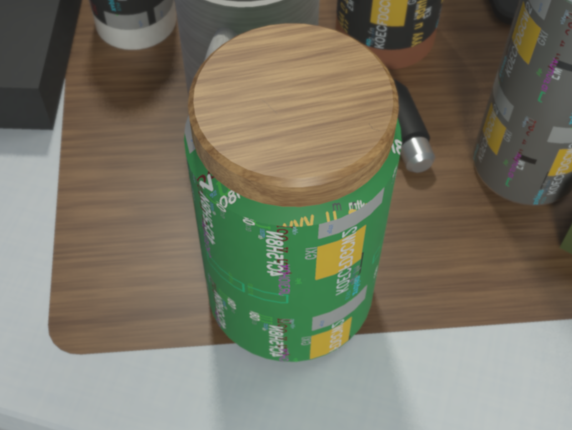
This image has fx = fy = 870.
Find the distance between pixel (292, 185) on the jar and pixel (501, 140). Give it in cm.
16.3

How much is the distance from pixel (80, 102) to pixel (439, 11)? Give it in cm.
19.4

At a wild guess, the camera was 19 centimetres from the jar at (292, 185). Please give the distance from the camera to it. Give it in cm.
26.6

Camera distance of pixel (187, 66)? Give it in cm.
42.2

